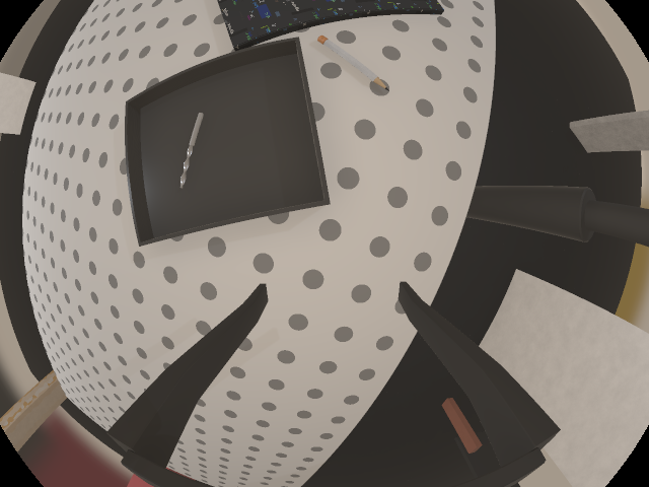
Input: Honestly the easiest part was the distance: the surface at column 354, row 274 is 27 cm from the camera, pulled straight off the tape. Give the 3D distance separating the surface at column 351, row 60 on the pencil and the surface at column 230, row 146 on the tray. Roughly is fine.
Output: Around 17 cm.
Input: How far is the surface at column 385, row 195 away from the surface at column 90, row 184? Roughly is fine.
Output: Around 45 cm.
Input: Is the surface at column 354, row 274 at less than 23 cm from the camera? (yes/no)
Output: No.
